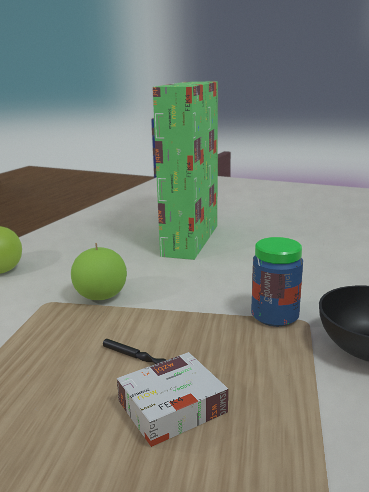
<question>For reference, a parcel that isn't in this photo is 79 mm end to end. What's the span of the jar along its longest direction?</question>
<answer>110 mm</answer>
